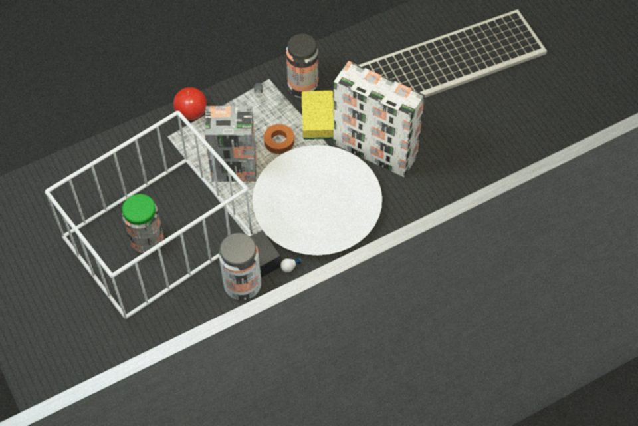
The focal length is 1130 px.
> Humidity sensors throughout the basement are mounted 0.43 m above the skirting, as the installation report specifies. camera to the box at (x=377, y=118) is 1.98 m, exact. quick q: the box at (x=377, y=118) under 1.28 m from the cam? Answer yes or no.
No.
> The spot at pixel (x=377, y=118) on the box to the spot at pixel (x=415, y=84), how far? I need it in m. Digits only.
0.23
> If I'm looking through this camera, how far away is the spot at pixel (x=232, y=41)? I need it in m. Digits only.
2.96
